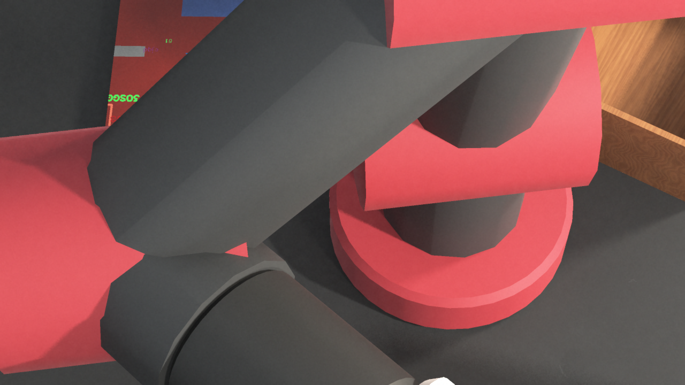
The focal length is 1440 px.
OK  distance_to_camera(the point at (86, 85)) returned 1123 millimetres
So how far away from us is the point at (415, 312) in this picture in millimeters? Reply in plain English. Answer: The z-distance from the camera to the point at (415, 312) is 999 millimetres.
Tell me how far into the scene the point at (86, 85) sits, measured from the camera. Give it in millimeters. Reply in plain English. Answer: The point at (86, 85) sits 1123 millimetres from the camera.
